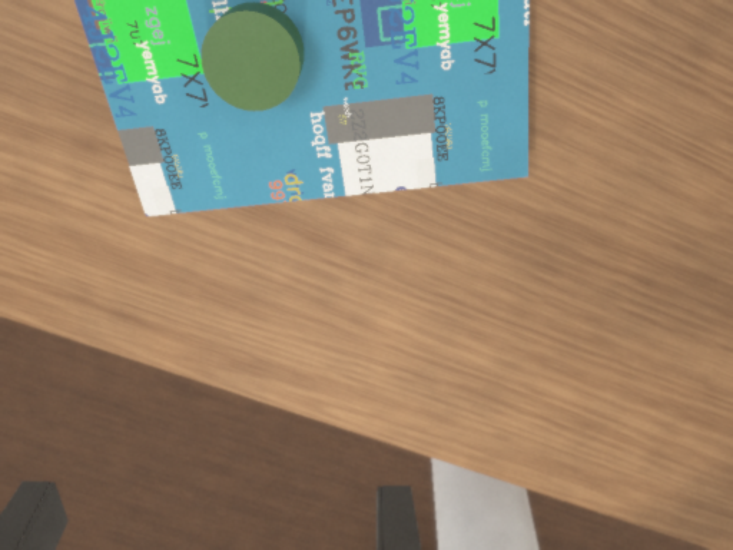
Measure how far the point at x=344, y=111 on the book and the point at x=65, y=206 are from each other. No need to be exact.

Around 18 cm, point to point.

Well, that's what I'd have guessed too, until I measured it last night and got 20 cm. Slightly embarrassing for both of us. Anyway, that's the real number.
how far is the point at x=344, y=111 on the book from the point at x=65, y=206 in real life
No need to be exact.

I get 20 cm.

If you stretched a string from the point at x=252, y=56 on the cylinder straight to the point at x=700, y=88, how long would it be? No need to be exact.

Straight line: 26 cm.

